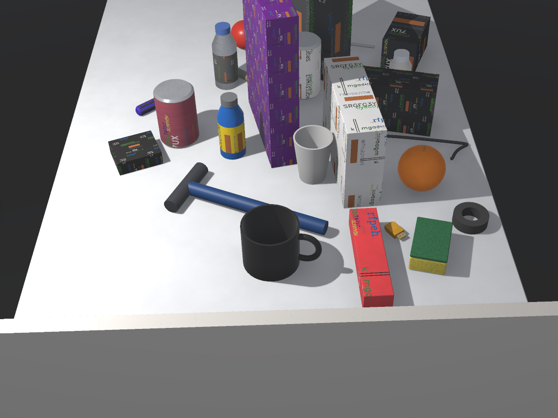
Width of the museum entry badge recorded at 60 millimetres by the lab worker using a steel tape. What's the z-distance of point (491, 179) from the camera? approximately 2775 millimetres
